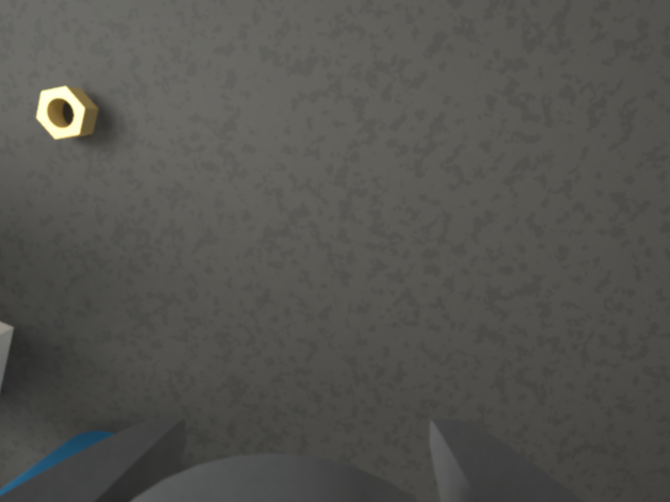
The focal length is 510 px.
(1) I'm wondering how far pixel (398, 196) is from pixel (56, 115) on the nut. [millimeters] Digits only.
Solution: 150
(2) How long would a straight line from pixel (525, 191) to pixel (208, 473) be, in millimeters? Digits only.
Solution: 174
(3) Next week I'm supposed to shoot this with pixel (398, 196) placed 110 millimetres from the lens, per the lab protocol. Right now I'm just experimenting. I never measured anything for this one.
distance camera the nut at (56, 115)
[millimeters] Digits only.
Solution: 217
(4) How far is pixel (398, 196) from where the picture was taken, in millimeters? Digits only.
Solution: 212
